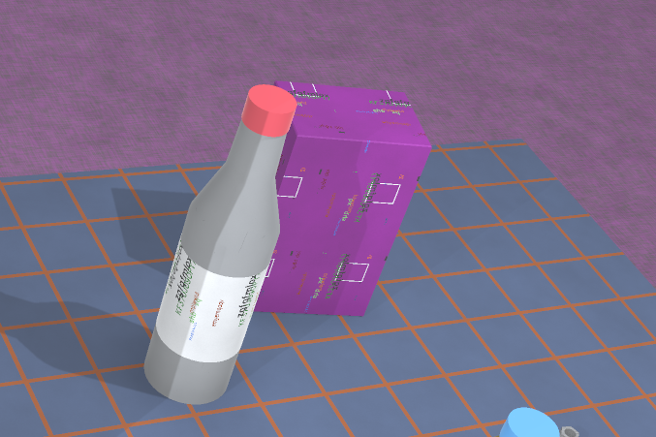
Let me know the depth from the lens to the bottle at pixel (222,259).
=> 957 mm
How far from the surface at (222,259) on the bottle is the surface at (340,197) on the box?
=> 147 mm
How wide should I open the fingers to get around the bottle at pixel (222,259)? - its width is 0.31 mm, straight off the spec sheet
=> That 0.31 mm doesn't fit this picture. I'd estimate 58 mm.
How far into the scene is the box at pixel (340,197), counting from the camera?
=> 1068 mm
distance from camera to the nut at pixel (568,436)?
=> 1096 mm
